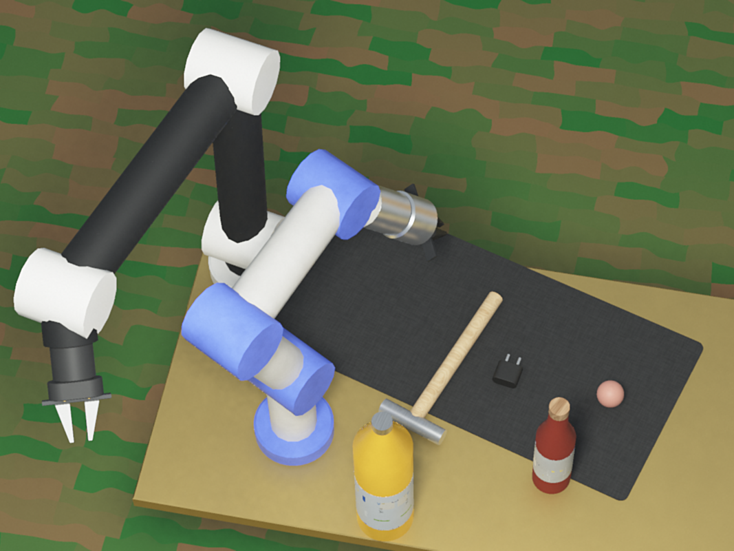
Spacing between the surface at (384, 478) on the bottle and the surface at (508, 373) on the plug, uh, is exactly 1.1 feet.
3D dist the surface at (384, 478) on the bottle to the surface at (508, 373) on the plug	1.1 feet
